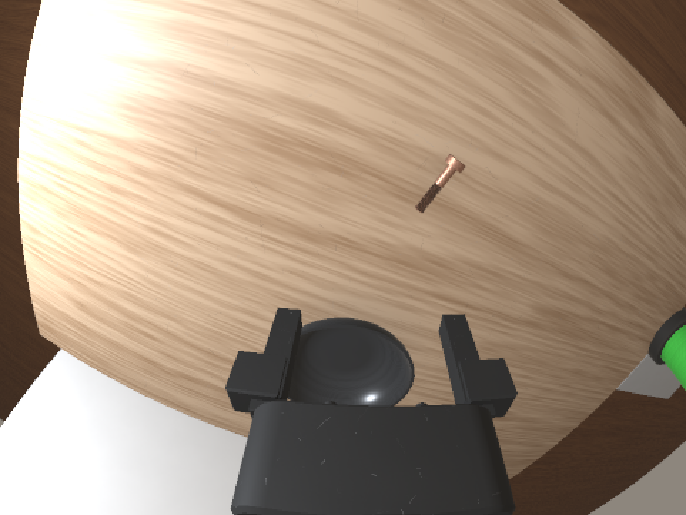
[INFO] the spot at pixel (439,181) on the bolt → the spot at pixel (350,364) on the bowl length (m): 0.2
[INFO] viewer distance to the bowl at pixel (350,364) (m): 0.34
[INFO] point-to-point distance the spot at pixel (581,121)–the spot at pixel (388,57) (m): 0.17
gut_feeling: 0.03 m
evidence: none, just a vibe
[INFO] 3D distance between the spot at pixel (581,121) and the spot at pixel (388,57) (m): 0.17
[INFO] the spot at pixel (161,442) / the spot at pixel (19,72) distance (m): 1.41
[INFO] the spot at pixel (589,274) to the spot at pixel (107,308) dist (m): 0.53
